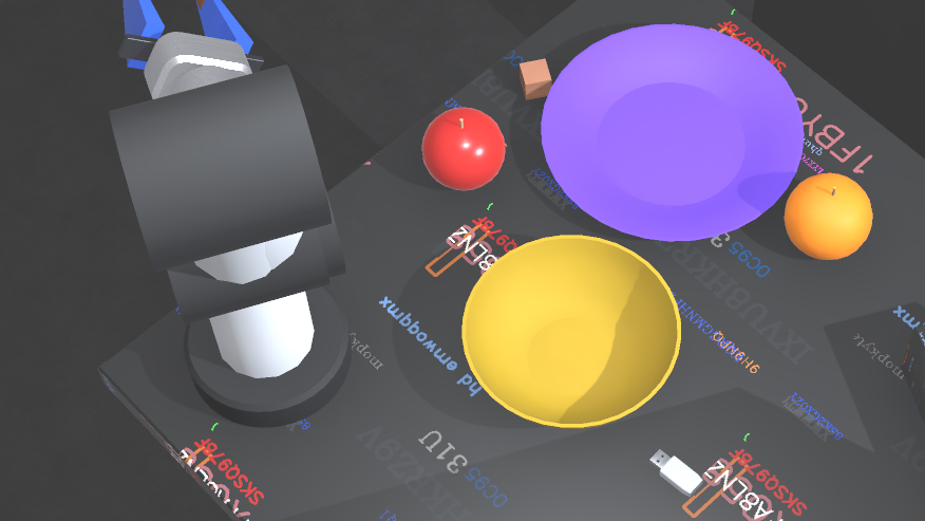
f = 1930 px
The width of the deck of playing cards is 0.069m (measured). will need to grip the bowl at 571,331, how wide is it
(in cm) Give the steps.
Depth ≈ 146.3 cm
Edge pixels: (463, 331), (680, 331)
Apparent size = 680 - 463 = 217 px
Physical size = depth × apparent size / focal length = 146.3 × 217 / 1930 = 16.4 cm
